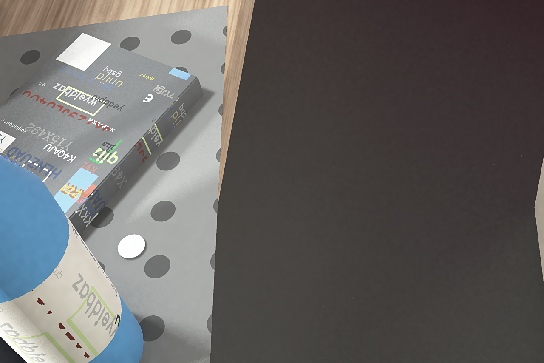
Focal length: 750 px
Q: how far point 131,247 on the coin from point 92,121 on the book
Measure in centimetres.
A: Close to 10.6 cm.
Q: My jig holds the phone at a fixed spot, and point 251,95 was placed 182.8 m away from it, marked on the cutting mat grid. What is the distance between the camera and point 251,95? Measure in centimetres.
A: 182.8 m can't be right. It looks like about 182.8 cm.
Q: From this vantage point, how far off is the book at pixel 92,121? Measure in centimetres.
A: Estimated at 53.3 cm.
